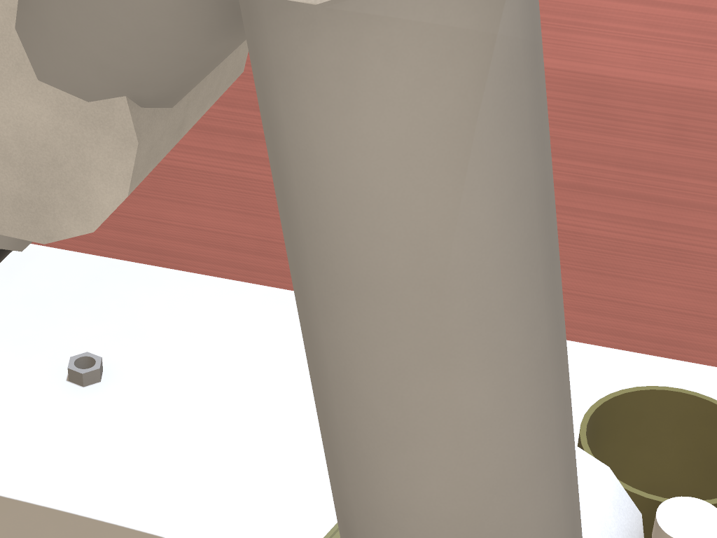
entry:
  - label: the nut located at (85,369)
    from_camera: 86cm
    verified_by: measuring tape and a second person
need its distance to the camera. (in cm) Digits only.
86
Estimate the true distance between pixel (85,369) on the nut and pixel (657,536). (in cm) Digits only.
38.4
